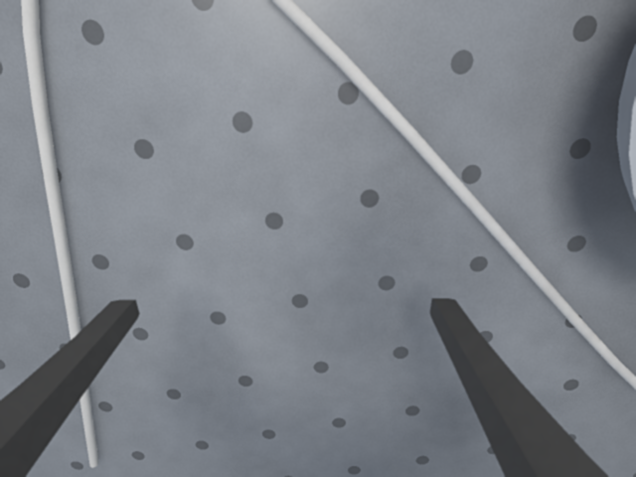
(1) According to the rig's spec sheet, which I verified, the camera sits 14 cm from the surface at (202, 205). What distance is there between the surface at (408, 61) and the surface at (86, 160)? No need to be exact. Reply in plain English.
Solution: It comes to 13 cm.
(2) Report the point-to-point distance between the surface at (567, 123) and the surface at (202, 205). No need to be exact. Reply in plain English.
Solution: I get 14 cm.
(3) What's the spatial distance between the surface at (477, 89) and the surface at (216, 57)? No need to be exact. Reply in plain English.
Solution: 9 cm
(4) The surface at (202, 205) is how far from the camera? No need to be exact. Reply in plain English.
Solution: According to the information above, 14 cm.
